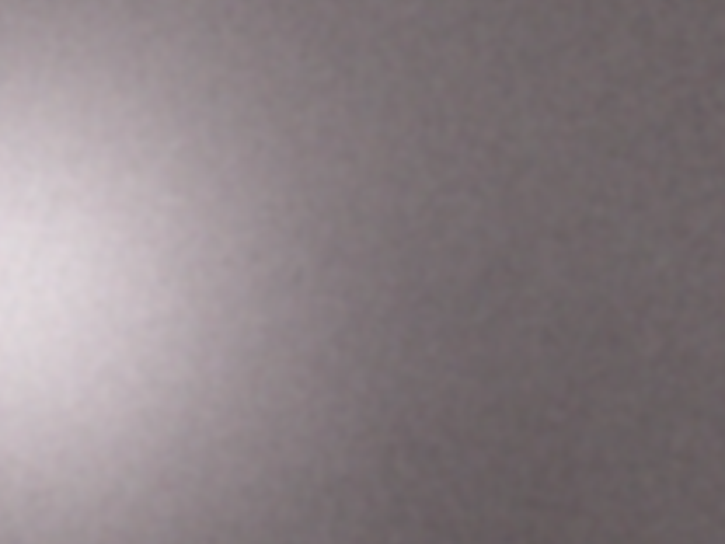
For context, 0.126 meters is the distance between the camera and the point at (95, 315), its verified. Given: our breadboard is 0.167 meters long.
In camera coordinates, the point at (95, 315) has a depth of 0.126 meters.
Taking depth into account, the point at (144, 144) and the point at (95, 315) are 0.013 meters apart.
